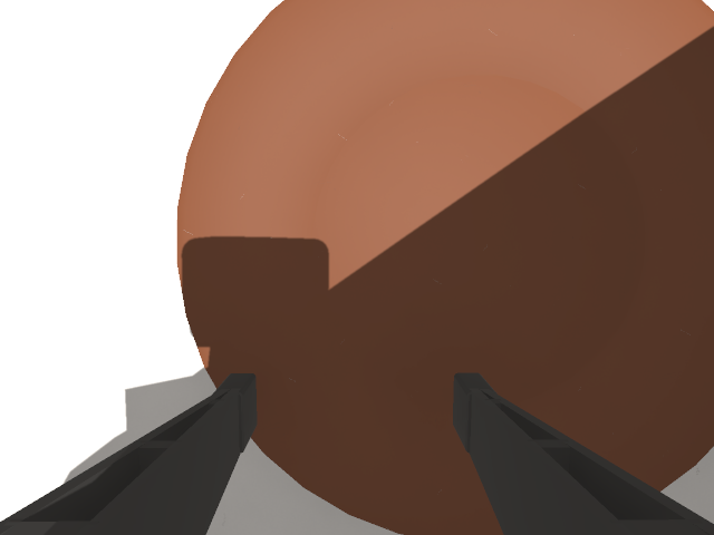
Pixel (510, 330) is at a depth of 15.5cm.
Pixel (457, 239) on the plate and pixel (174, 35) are 13.8cm apart.
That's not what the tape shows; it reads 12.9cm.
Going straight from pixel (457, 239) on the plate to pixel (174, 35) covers 12.9cm.
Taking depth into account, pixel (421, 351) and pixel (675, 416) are 9.1cm apart.
